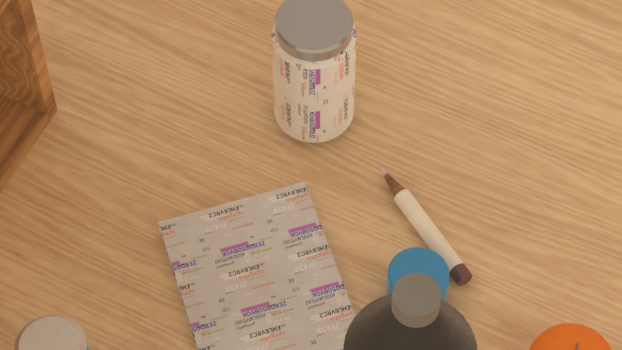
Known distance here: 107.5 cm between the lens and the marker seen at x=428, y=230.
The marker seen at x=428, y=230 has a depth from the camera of 107.5 cm.
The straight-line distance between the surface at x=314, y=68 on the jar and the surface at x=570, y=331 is 23.9 cm.
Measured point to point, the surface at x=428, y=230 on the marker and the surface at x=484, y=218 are 4.5 cm apart.
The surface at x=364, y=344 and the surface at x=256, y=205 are 28.9 cm apart.
